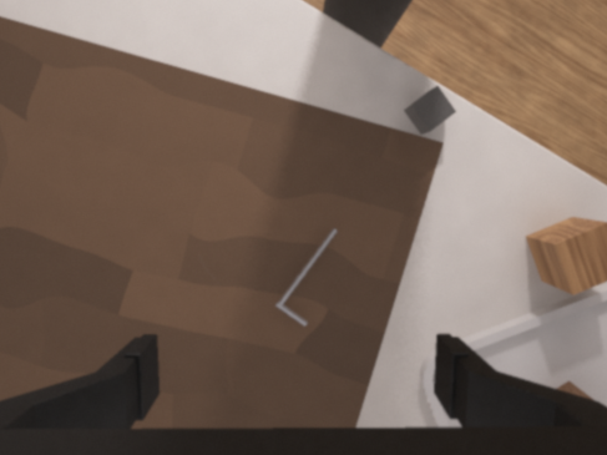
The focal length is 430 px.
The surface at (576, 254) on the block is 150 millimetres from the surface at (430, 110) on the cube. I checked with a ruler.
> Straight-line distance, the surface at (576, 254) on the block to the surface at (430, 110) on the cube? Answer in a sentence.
The direct distance between the surface at (576, 254) on the block and the surface at (430, 110) on the cube works out to 150 millimetres.
